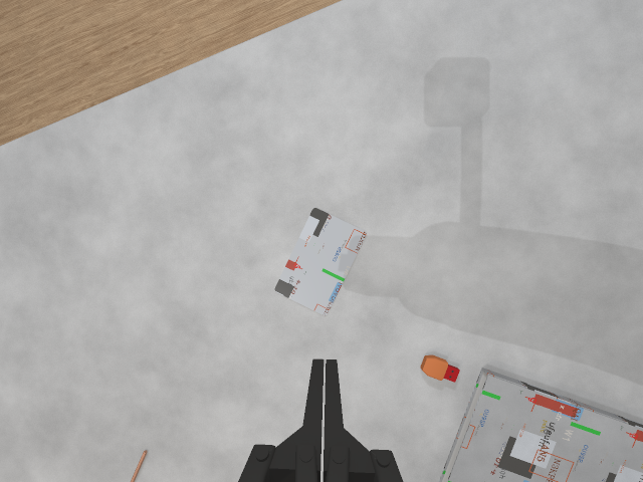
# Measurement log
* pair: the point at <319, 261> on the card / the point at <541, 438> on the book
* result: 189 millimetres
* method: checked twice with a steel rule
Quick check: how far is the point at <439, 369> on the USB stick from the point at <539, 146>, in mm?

I get 166 millimetres.

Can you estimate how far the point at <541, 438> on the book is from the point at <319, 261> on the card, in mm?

It comes to 189 millimetres.

